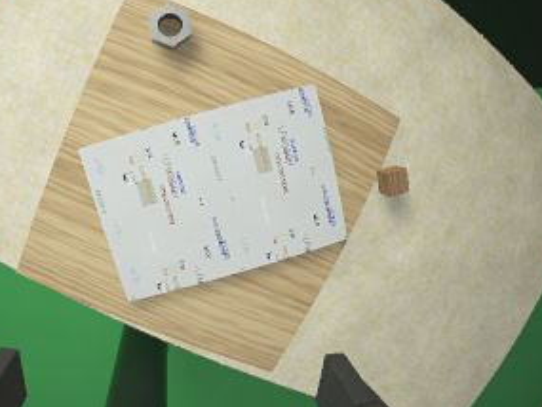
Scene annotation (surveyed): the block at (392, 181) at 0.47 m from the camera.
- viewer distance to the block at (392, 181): 0.47 m
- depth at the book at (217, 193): 0.44 m
